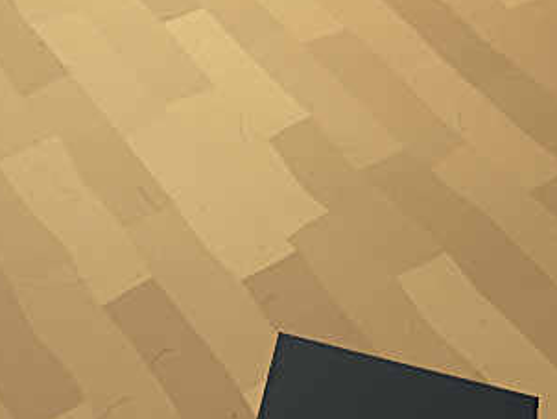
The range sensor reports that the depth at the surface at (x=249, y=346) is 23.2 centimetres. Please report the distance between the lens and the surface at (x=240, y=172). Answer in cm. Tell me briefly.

26.7 centimetres from the camera.

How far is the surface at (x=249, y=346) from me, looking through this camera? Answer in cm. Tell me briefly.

The depth is 23.2 centimetres.

